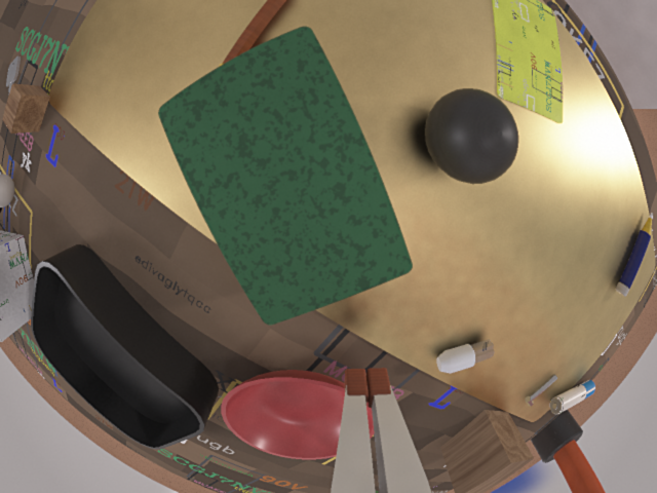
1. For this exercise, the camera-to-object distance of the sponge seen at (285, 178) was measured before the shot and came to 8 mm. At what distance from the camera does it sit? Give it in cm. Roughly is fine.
I think there's been a mix-up: it looks like 8 centimetres, not 8 mm.
